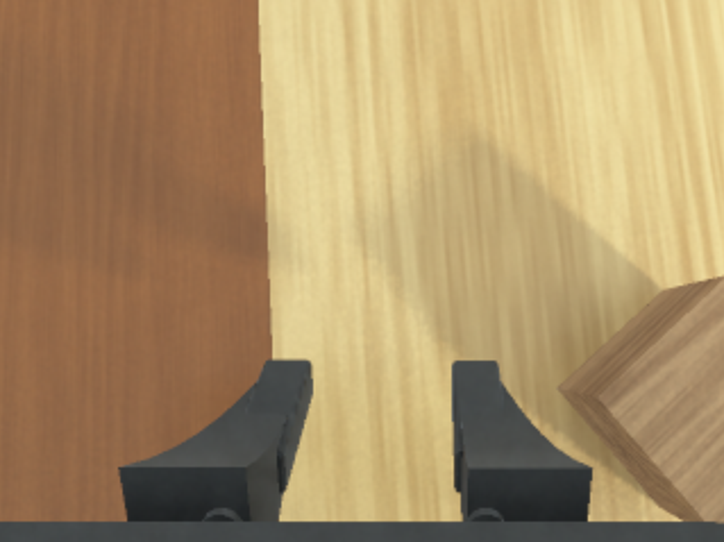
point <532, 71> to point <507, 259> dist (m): 0.05
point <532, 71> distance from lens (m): 0.185
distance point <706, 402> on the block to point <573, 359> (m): 0.041
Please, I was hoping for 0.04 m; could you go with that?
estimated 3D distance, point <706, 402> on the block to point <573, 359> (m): 0.041
